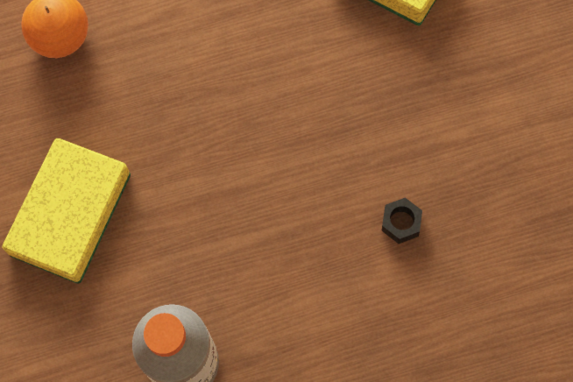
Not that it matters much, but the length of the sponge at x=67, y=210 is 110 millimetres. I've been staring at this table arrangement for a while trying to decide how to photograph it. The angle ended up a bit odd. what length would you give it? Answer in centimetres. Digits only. 11
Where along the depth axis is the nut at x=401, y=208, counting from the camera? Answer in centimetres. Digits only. 105.3
